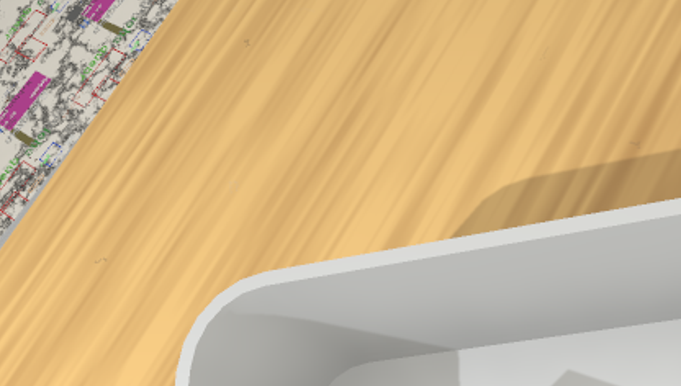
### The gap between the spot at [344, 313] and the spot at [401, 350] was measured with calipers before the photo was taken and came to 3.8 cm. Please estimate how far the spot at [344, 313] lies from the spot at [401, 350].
3.8 cm.

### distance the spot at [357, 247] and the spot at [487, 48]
9.5 cm.

